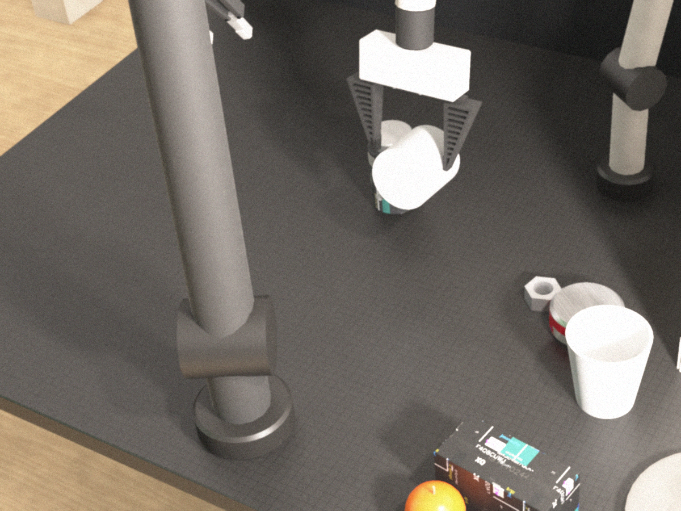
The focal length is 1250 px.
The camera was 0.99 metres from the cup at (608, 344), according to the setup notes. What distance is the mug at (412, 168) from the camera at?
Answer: The depth is 1.044 metres.
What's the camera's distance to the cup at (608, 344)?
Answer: It's 0.99 metres, as stated.
